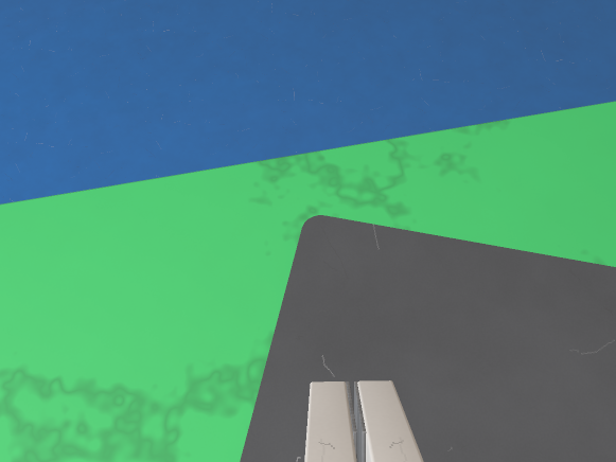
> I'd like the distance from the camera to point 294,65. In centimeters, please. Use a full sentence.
The z-distance from the camera to point 294,65 is 164.4 centimetres.
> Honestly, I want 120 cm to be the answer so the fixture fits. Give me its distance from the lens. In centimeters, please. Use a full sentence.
The scene depth at point 294,65 is 164.4 centimetres.
